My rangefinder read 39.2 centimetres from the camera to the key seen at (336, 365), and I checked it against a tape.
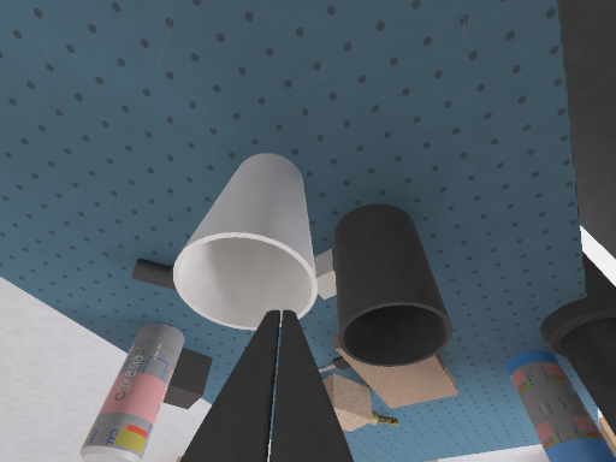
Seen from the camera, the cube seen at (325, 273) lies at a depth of 26.3 centimetres.
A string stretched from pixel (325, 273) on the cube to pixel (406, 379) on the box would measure 20.4 centimetres.
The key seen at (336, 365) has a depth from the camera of 39.2 centimetres.
